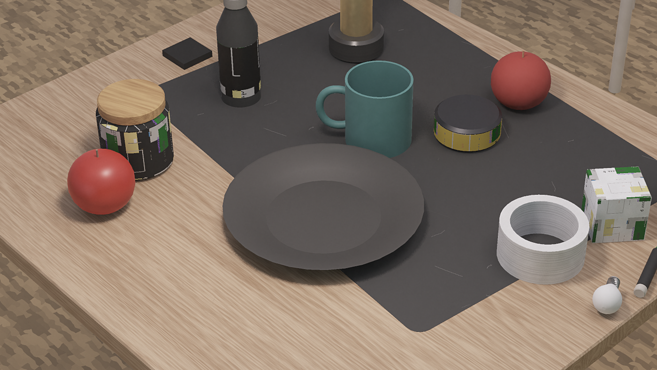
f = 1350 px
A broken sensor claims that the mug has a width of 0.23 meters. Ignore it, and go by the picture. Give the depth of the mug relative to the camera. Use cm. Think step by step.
Physical size ~ 12.0 cm
Opposite edges: (315, 107), (412, 110)
Apparent size = sqrt((412 - 315)**2 + (110 - 107)**2) = 97 px
Distance from the camera = focal length * physical size / apparent size = 1350 * 12.0 / 97 = 167.0 cm
